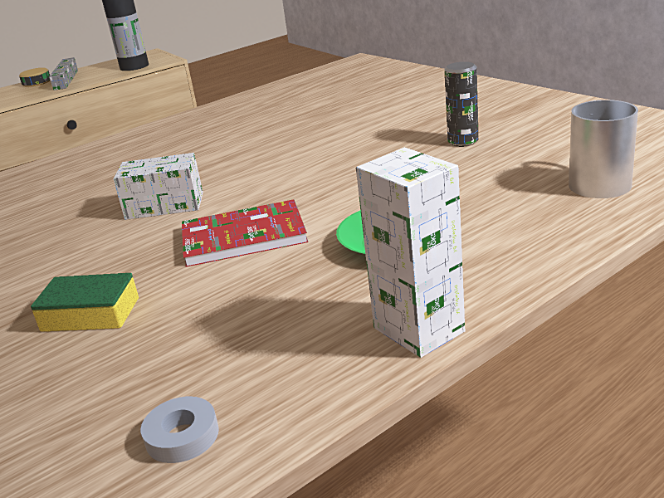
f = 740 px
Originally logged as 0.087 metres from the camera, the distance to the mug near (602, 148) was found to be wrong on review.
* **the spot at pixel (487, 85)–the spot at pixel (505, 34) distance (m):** 2.511
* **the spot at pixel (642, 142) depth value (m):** 1.191
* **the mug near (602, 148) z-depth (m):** 1.002
